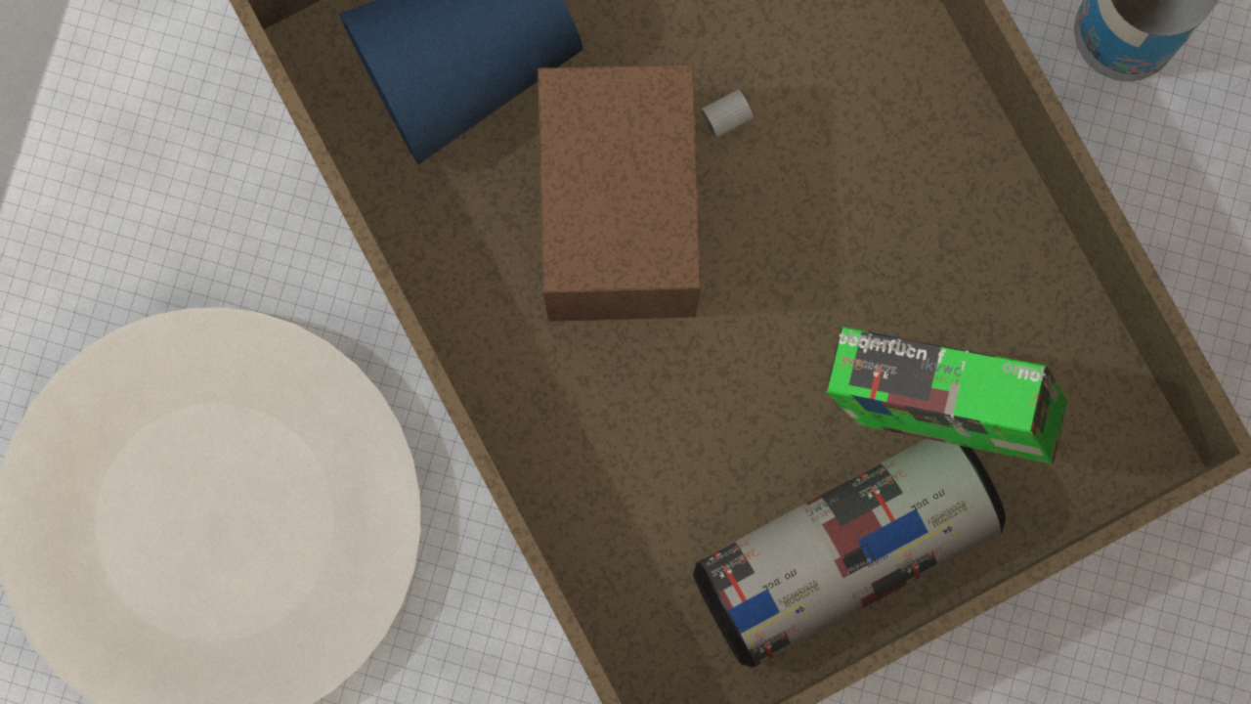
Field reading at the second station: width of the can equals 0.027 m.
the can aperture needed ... 0.027 m.
